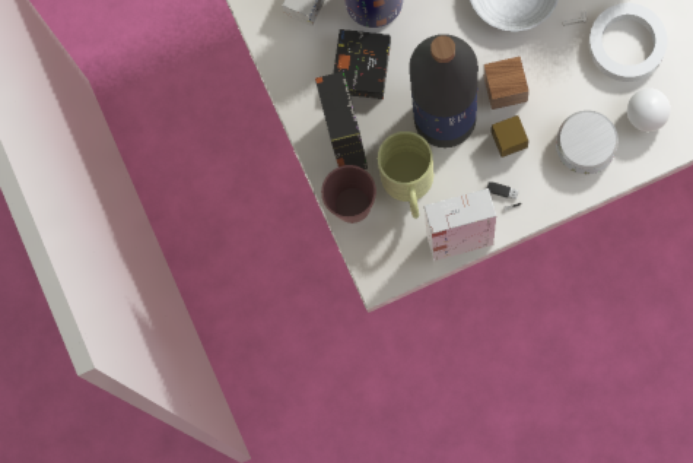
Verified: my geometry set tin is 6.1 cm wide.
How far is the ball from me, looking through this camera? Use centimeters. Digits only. 223
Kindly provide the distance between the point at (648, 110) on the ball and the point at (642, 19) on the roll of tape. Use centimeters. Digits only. 15
